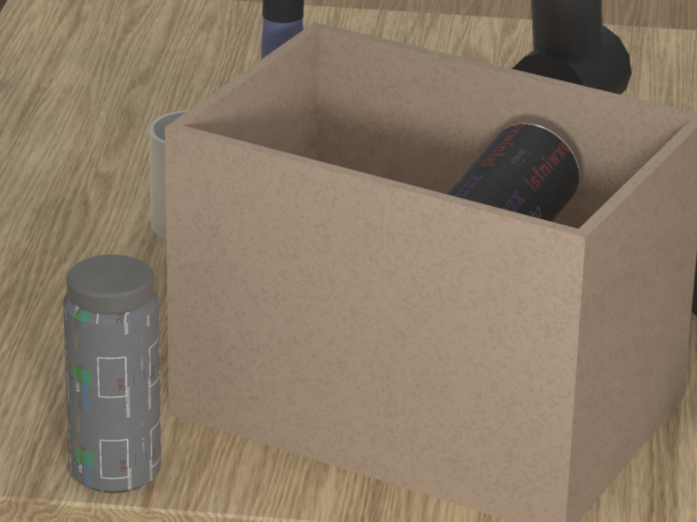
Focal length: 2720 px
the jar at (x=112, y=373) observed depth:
1.74 metres
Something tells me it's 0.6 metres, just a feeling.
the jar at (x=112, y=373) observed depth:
1.74 metres
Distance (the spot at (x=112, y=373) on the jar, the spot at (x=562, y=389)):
0.29 metres
